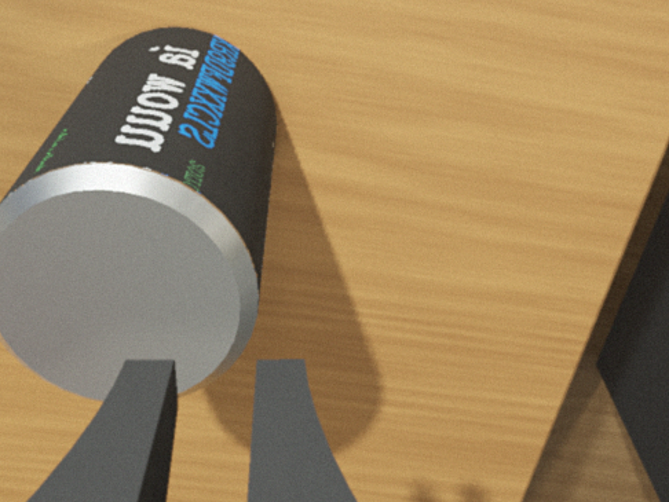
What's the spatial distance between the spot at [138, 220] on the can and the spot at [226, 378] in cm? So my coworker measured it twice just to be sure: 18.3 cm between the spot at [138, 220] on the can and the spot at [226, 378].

18.3 cm

